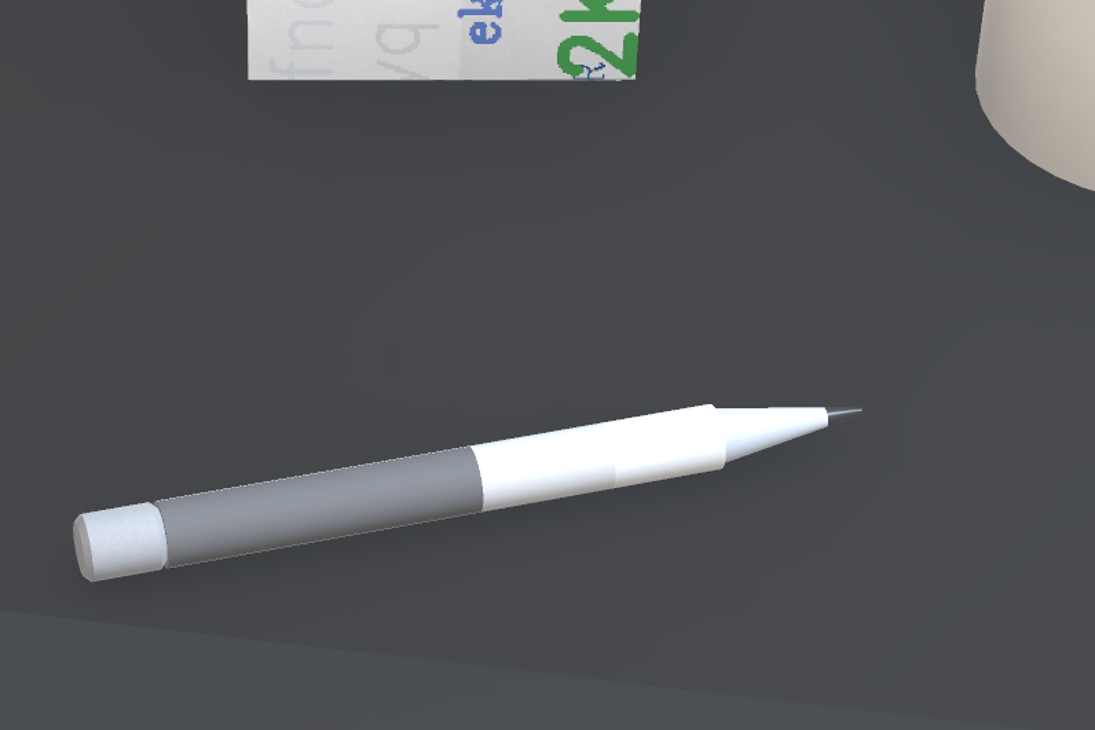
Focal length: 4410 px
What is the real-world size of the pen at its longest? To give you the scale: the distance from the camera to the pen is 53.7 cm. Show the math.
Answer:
Distance from the camera ~ 53.7 cm, as given
Edge pixels: (76, 549), (861, 411)
Span in pixels = sqrt((861 - 76)**2 + (549 - 411)**2) = 797 px
Actual span = distance from the camera * span in pixels / focal length = 53.7 * 797 / 4410 = 9.7 cm
